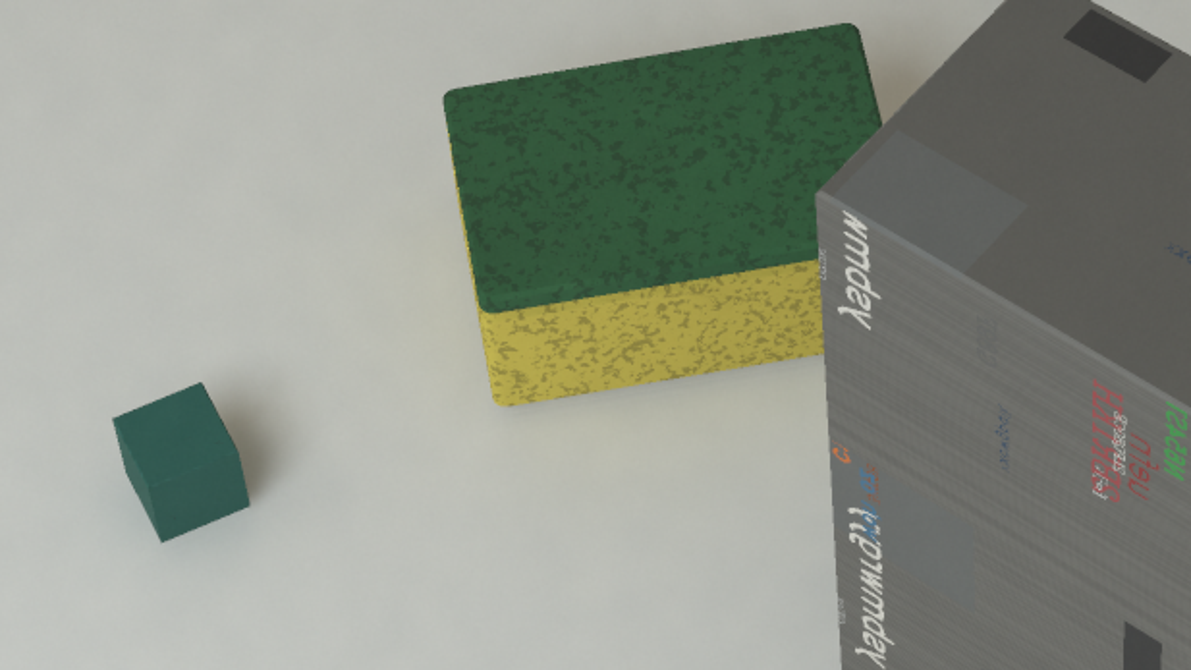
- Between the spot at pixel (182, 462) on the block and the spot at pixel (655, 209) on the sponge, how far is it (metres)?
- Looks like 0.115 m.
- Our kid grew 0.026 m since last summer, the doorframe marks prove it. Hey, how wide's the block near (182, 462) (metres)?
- It's about 0.023 m across.
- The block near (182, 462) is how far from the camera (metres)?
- Maybe 1.062 m.
